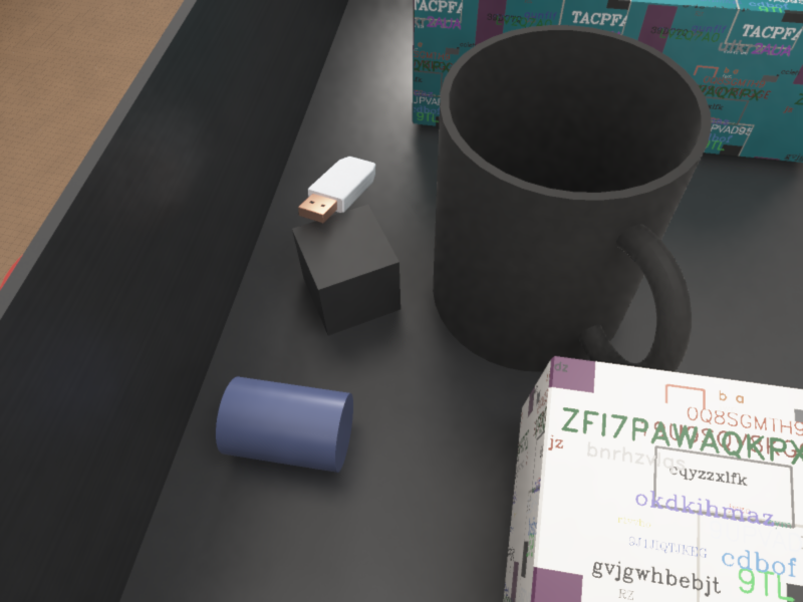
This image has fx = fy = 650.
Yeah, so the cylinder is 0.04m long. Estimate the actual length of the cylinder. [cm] 4 cm
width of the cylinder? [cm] about 2.3 cm
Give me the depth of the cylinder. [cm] about 19.1 cm
